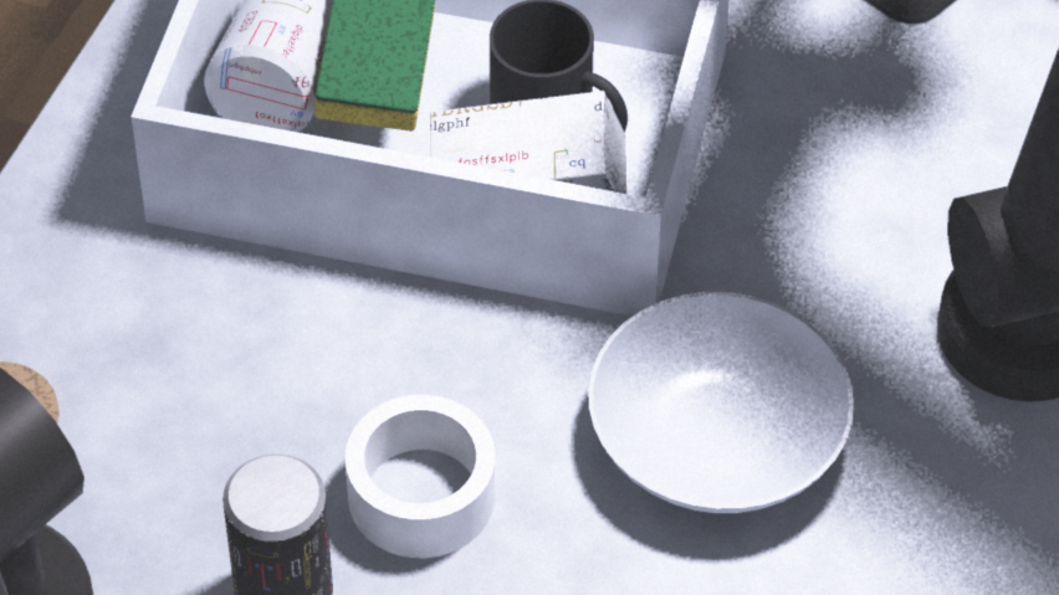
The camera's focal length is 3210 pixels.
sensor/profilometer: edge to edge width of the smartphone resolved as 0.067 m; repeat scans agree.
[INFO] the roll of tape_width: 0.1 m.
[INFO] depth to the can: 2 m.
